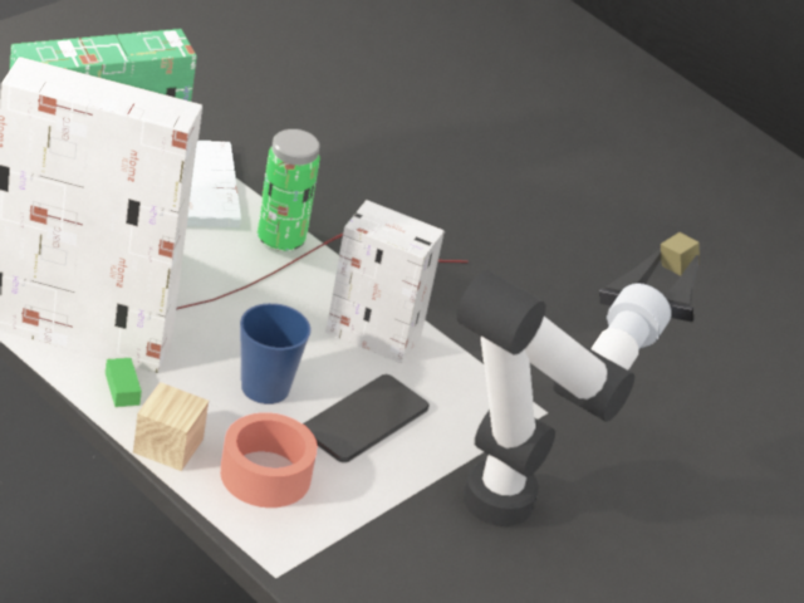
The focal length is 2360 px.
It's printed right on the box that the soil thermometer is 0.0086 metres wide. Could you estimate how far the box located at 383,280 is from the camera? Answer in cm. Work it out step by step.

Physical span ≈ 11.0 cm
Opposite edges: (337, 272), (429, 292)
Apparent span = √((429 − 337)² + (292 − 272)²) = 94 px
Distance = focal length × physical span ÷ apparent span = 2360 × 11.0 ÷ 94 = 276.2 cm
